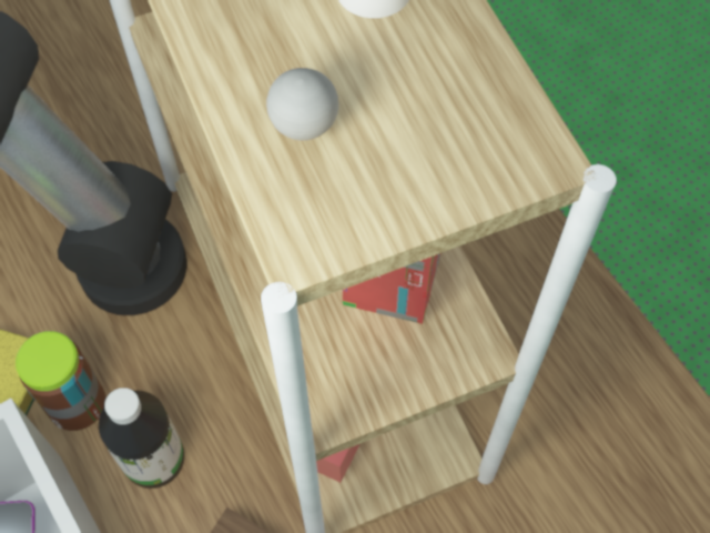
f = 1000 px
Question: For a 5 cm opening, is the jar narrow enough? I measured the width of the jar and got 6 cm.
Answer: No.

